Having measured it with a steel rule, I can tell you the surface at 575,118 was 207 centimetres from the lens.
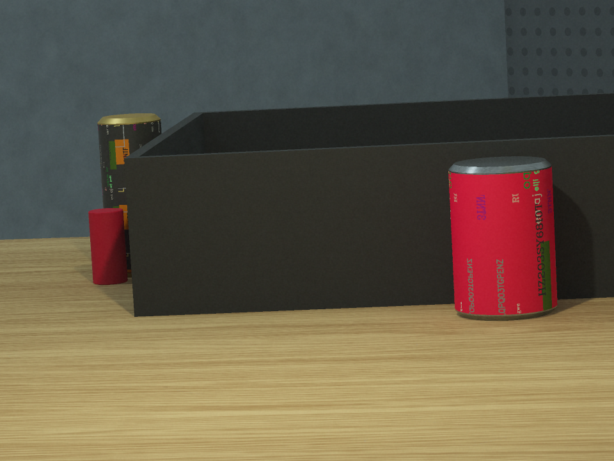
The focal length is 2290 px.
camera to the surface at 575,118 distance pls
207 centimetres
